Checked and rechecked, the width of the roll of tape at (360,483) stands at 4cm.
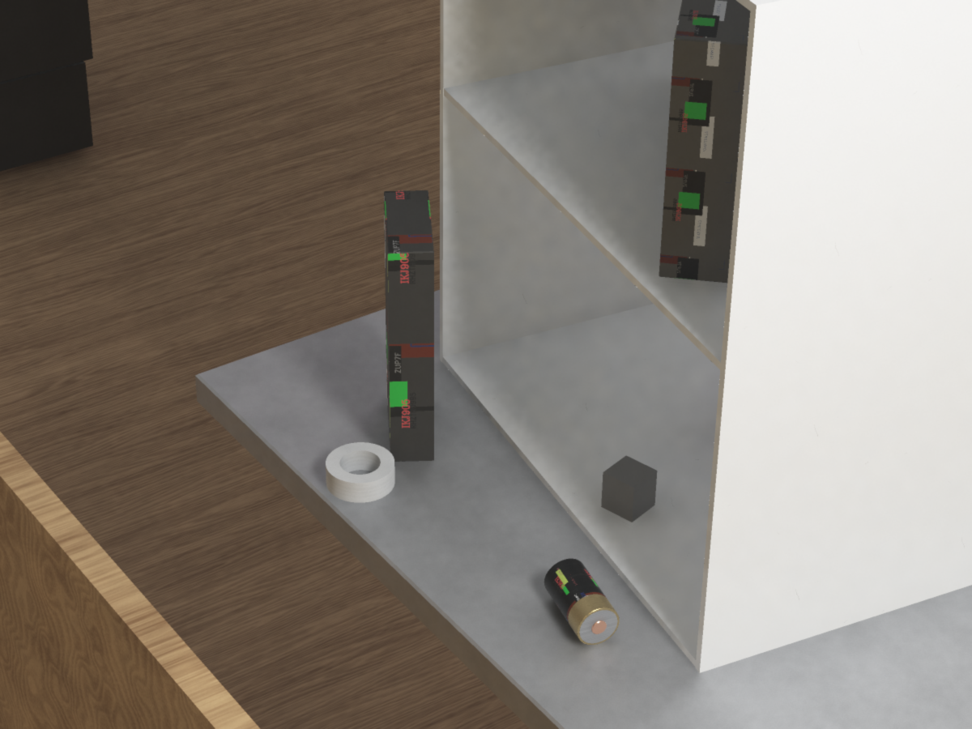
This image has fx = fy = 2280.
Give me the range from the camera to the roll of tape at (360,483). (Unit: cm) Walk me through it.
True size: about 4.0 cm, as given
Opposite edges: (326, 472), (394, 472)
Apparent size = 394 - 326 = 68 px
Depth = focal length * true size / apparent size = 2280 * 4.0 / 68 = 134.1 cm
